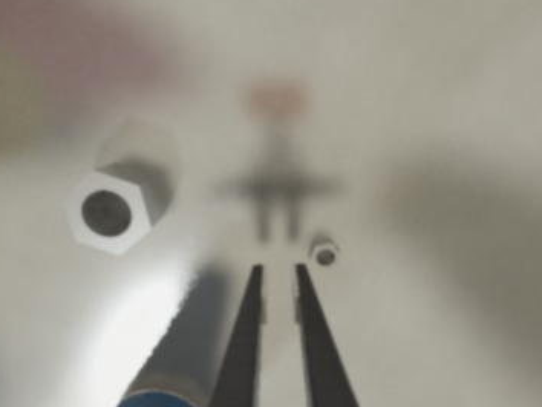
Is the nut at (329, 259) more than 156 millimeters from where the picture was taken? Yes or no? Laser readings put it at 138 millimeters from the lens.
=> No.
